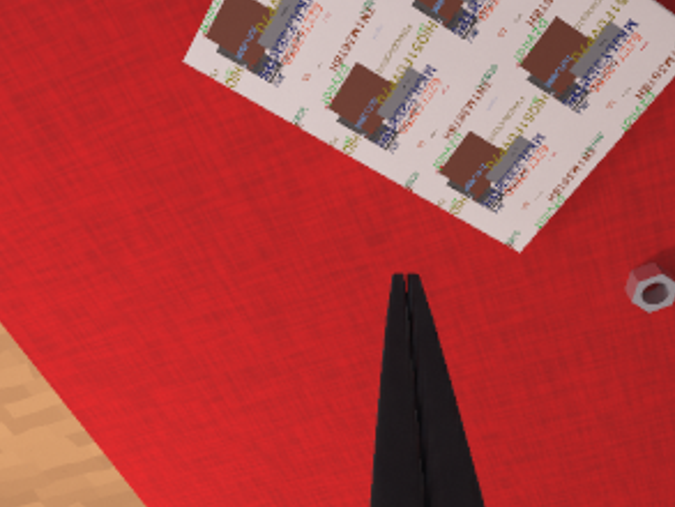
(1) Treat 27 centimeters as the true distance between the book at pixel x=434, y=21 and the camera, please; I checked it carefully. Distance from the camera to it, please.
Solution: 27 centimeters
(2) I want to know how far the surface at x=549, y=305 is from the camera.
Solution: ~36.5 centimeters
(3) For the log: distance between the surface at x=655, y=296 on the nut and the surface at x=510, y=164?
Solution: ~11.8 centimeters
